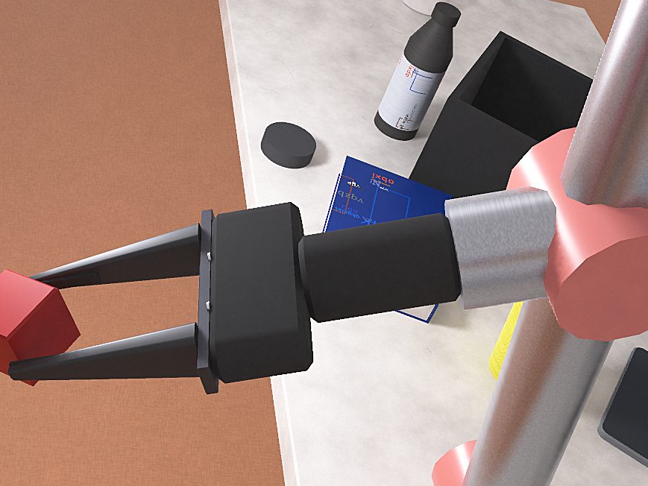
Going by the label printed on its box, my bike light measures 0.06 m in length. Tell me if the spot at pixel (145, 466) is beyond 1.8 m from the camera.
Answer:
no
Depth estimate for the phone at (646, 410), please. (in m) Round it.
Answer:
1
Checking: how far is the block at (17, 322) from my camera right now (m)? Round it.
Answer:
0.49
